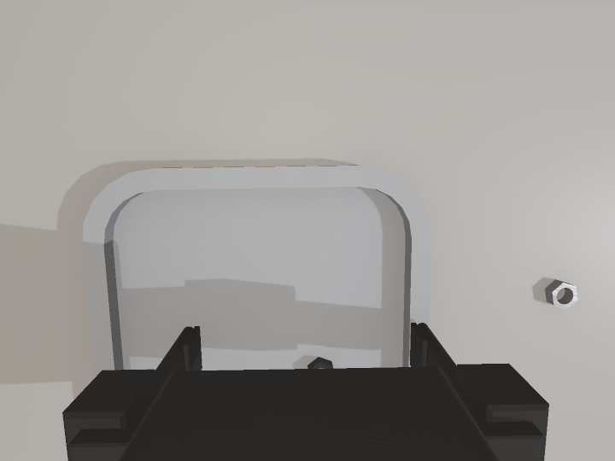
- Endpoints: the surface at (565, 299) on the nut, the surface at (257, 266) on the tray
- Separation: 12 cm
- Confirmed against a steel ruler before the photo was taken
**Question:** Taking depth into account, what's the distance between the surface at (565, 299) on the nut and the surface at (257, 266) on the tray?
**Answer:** 12 cm.

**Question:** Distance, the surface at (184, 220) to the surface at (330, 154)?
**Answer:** Approx. 5.8 cm.

